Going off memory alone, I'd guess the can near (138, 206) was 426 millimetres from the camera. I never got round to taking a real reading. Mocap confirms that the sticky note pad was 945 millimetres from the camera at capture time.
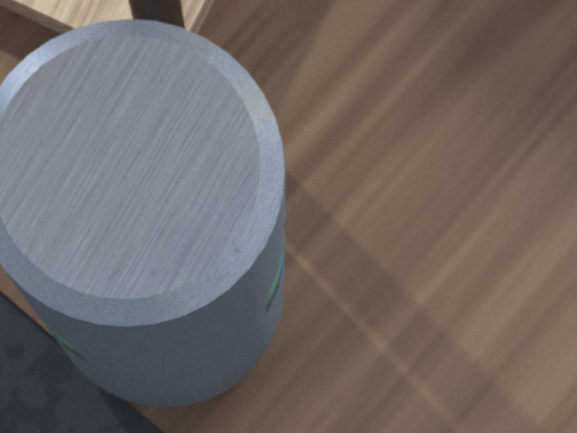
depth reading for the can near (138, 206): 359 millimetres.
